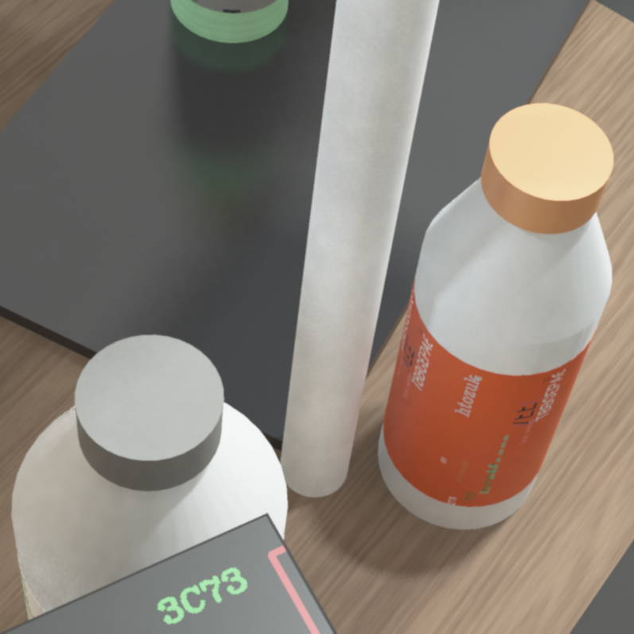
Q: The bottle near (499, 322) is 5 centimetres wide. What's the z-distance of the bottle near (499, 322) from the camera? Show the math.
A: Real size: about 5.0 cm (from the question)
Edges: (410, 295), (592, 337)
Size in the image = sqrt((592 - 410)^2 + (337 - 295)^2) = 187 px
Focal length: about 1600 px
Distance = focal length * real size / size in the image = 1600 * 5.0 / 187 = 42.8 cm
